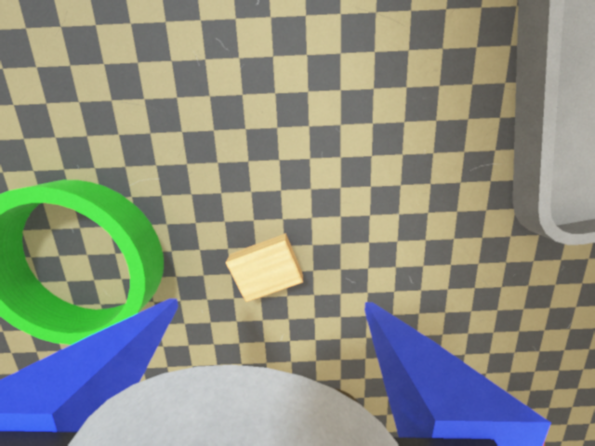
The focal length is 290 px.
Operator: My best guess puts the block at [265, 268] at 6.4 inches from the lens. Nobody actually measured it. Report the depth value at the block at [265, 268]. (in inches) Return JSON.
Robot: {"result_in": 6.5}
